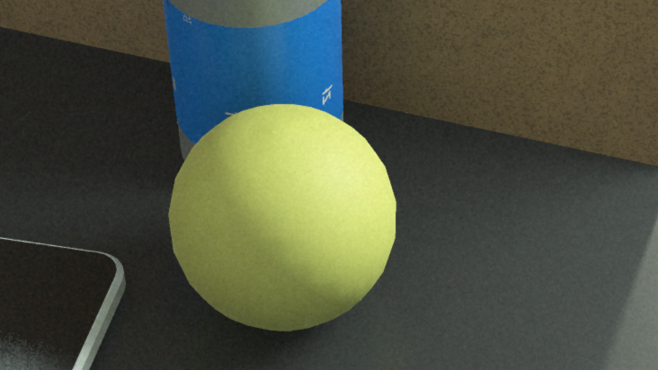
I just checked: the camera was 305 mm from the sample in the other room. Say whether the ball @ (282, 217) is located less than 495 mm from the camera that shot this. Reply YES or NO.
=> YES
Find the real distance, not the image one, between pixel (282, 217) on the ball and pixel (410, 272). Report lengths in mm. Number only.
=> 75
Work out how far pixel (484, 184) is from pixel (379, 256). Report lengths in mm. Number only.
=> 84
